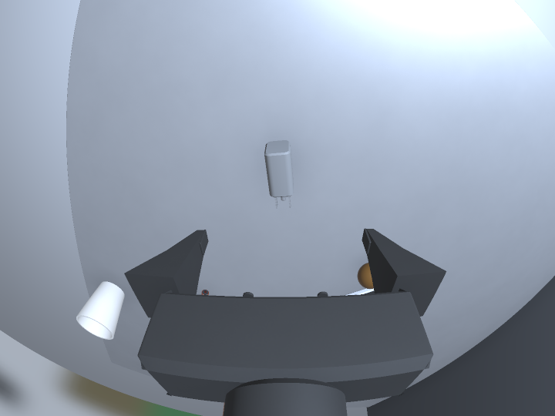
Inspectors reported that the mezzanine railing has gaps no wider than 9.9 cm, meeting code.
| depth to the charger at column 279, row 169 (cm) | 23.1 |
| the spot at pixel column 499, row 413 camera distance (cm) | 35.8 |
